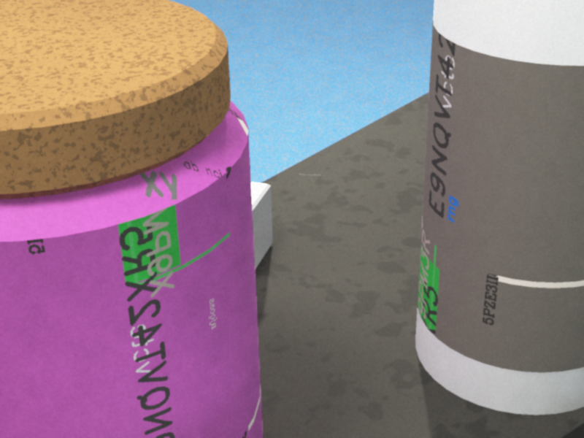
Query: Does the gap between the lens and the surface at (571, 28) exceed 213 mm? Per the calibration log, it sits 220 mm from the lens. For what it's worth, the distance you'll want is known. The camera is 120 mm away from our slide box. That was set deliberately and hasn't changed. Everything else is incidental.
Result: yes
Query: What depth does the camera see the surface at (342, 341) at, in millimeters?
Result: approx. 311 mm
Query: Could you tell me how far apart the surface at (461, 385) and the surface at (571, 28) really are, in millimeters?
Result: approx. 115 mm
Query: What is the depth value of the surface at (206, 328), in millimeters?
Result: approx. 190 mm
